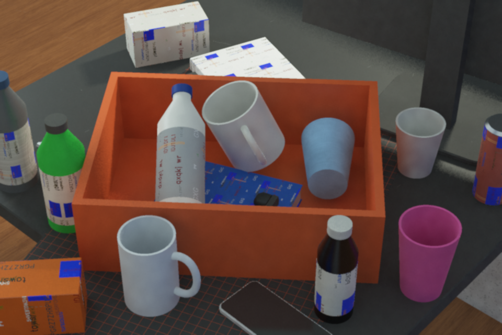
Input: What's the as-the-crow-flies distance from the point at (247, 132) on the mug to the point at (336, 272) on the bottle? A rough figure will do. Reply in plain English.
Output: Straight-line distance, the point at (247, 132) on the mug to the point at (336, 272) on the bottle: 0.3 metres.
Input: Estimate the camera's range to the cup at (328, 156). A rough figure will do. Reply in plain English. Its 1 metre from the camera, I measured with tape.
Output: Measured from the camera, the cup at (328, 156) is 1 metre away.
